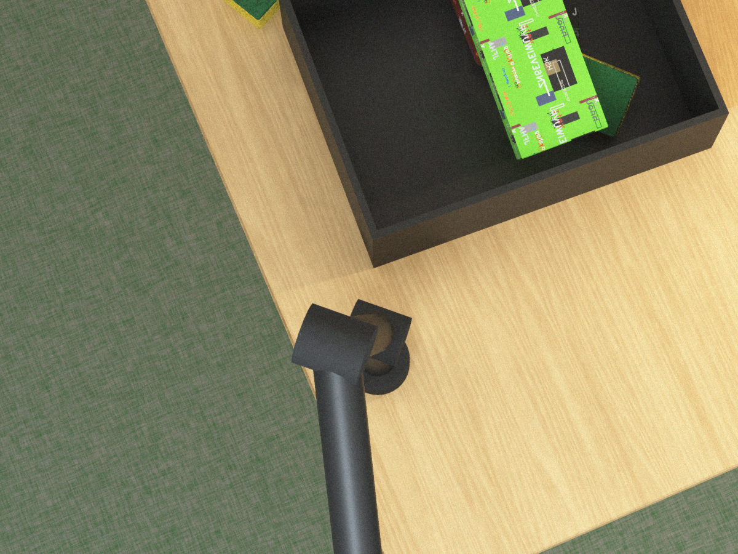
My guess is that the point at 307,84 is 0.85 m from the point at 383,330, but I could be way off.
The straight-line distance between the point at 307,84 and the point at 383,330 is 0.43 m.
